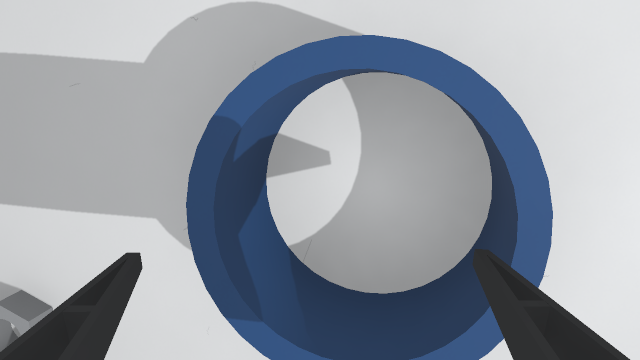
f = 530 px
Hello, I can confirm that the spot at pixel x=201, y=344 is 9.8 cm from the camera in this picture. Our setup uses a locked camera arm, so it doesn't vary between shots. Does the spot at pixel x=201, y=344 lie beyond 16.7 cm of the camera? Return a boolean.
false
